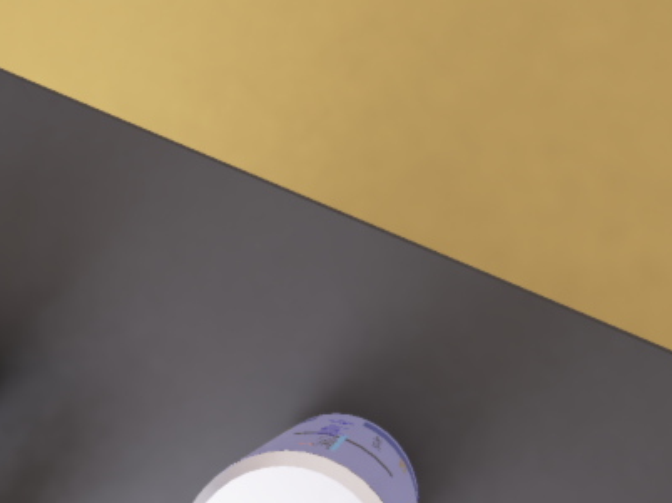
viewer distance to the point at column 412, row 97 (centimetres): 105.6
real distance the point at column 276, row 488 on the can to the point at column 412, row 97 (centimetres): 92.7
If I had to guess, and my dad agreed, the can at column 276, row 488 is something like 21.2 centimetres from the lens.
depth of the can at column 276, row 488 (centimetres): 19.9
